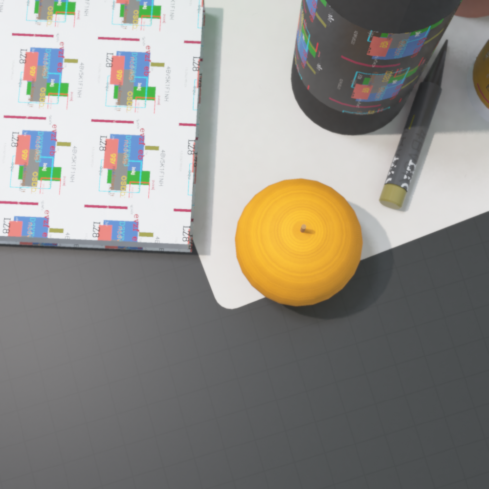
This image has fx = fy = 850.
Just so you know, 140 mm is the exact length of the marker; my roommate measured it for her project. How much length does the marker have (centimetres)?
14 cm
